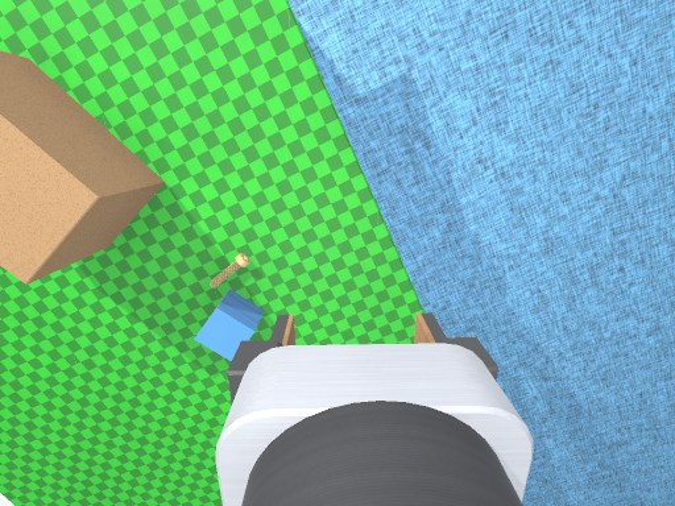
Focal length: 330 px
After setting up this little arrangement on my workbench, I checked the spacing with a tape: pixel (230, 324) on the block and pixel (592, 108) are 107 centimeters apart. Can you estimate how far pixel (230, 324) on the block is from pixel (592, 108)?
107 centimeters
